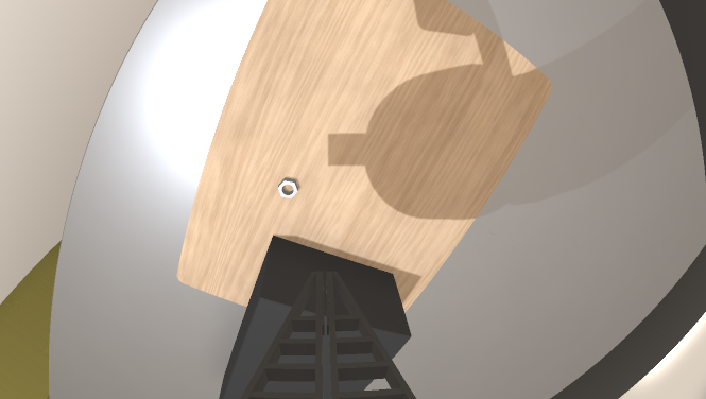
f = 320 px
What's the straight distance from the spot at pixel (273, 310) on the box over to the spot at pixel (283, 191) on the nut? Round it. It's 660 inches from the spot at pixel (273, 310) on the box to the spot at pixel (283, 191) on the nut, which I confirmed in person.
660 inches can't be right. It looks like about 3 inches.
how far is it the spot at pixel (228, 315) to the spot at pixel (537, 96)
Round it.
It's about 13 inches.
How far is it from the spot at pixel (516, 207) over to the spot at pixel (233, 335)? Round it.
Roughly 12 inches.
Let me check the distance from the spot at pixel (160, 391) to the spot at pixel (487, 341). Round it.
About 17 inches, straight-line.
